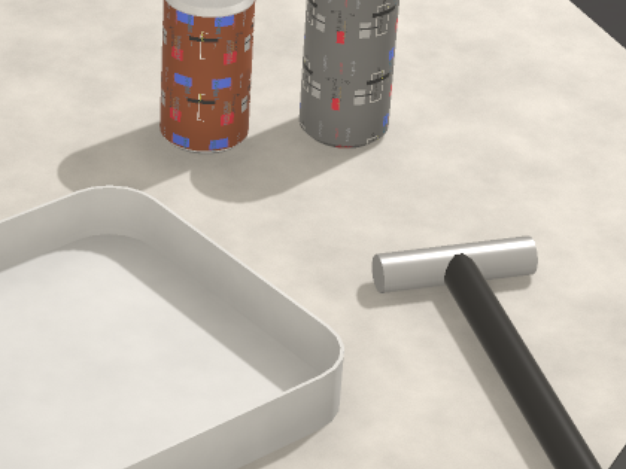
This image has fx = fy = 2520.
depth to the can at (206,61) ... 1.8 m
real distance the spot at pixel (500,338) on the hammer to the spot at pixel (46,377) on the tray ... 0.3 m
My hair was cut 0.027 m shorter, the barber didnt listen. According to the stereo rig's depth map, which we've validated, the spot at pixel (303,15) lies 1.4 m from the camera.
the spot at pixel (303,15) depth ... 1.4 m
